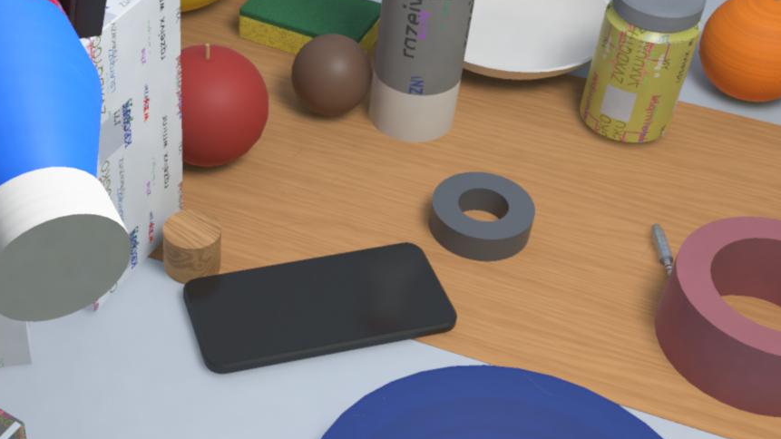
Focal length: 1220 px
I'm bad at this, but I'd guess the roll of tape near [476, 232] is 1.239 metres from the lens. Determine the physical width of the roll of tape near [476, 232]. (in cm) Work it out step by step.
Depth ≈ 76.7 cm
Edge pixels: (431, 208), (531, 225)
Span in pixels = √((531 - 431)² + (225 - 208)²) = 101 px
True span = depth · span in pixels / focal length = 76.7 · 101 / 1220 = 6.3 cm
